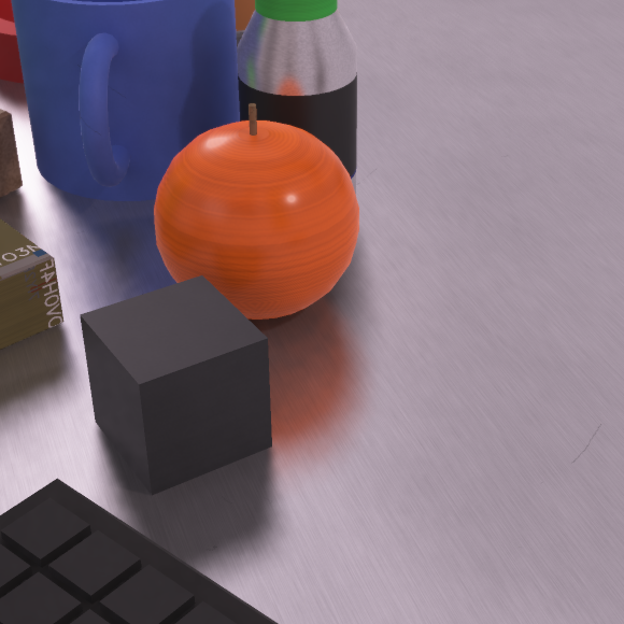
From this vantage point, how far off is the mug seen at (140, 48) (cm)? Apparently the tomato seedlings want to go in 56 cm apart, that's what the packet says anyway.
46.4 cm.
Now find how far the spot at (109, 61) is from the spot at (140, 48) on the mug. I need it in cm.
2.2 cm.
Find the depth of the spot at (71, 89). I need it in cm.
47.6 cm.
